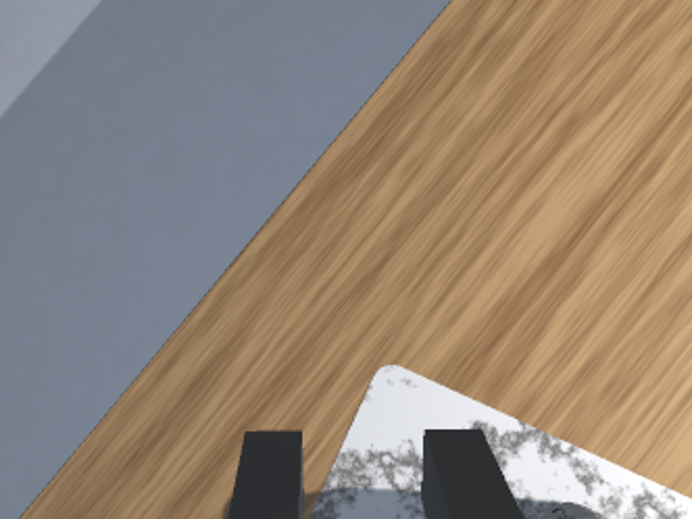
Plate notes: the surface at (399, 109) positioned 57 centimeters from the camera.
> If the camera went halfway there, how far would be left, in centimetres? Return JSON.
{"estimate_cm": 28.5}
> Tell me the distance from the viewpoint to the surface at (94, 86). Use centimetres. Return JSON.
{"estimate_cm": 177.8}
